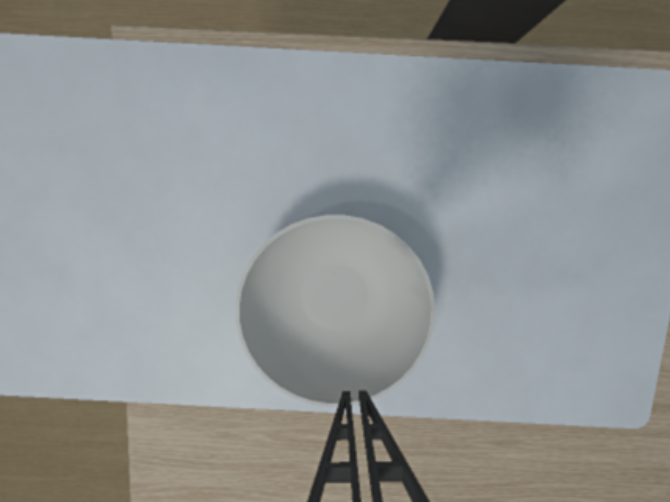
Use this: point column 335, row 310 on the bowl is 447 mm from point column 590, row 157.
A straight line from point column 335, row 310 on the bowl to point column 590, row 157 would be 447 mm long.
